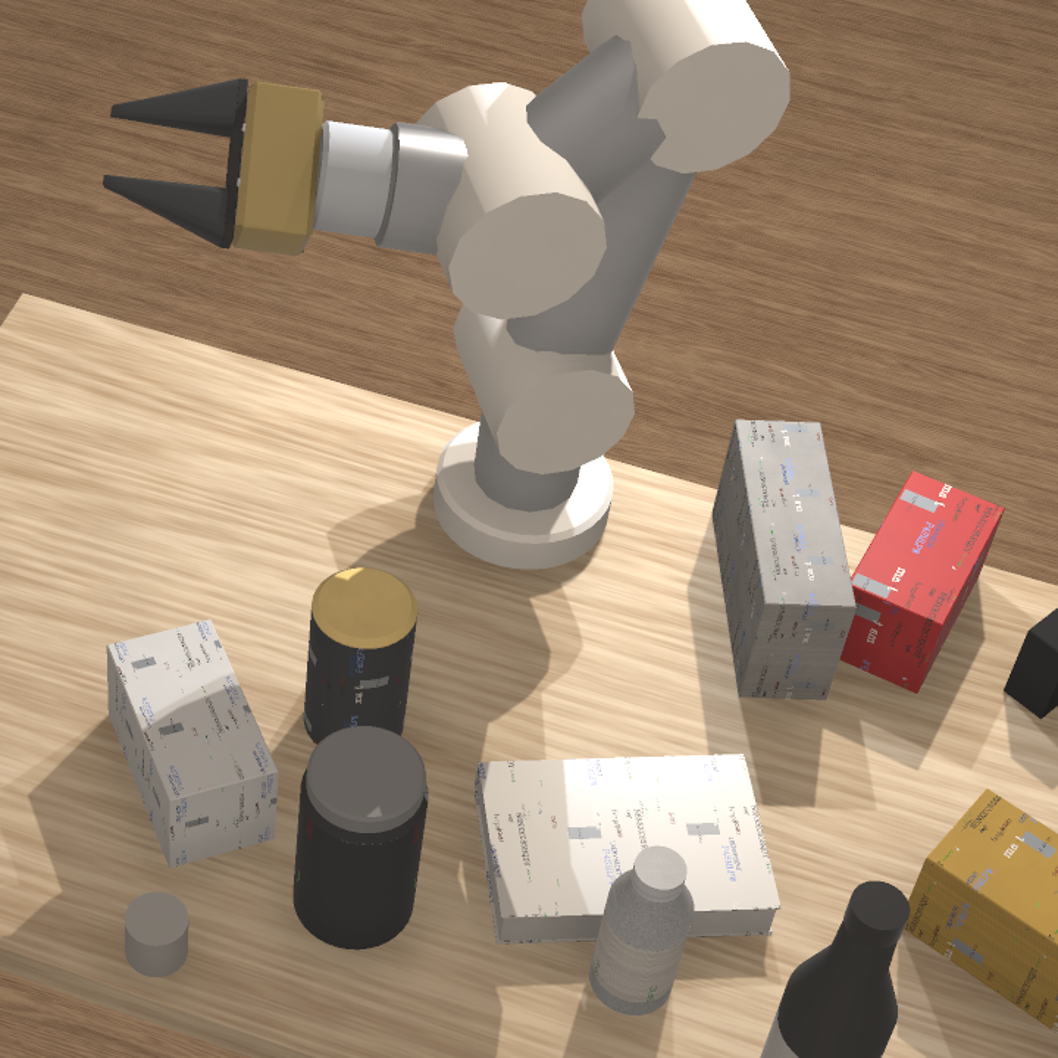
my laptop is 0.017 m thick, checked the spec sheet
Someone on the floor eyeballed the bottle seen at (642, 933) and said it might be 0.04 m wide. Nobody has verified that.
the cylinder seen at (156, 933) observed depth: 1.41 m
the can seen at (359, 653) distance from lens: 1.46 m
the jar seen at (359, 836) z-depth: 1.36 m
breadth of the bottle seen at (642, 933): 0.05 m
